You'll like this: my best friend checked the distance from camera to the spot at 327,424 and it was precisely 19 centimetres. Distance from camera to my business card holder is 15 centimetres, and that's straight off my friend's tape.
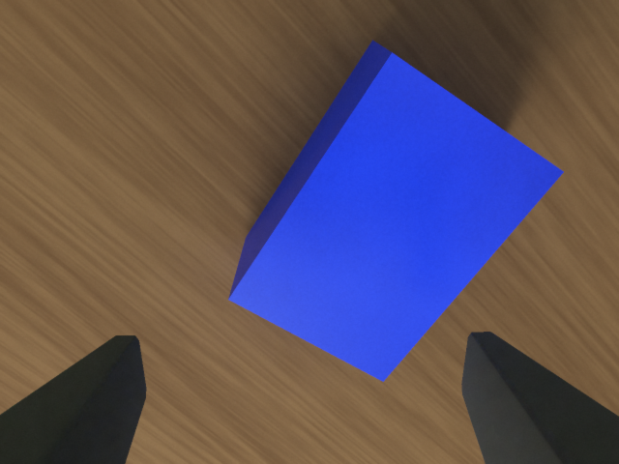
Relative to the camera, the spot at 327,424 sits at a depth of 19 centimetres.
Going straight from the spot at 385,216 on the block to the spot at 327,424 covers 10 centimetres.
